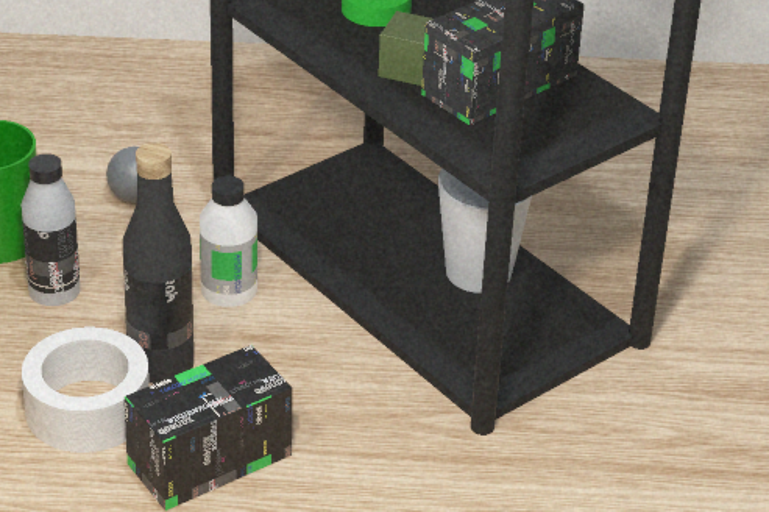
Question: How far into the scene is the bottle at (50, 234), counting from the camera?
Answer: About 1.8 m

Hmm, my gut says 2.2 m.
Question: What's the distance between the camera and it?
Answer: About 1.8 m

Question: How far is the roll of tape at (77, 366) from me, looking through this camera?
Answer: About 1.8 m

